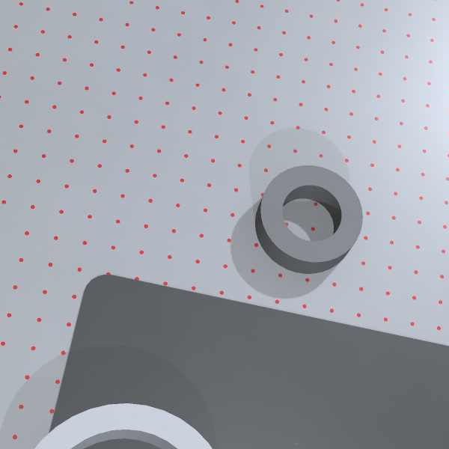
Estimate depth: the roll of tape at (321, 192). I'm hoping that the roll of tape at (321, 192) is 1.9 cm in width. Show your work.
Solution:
Physical span ≈ 5.4 cm
Edges: (262, 196), (354, 242)
Span in the image = √((354 − 262)² + (242 − 196)²) = 103 px
Focal length ≈ 1100 px
Distance = focal length × physical span ÷ span in the image = 1100 × 5.4 ÷ 103 = 57.7 cm
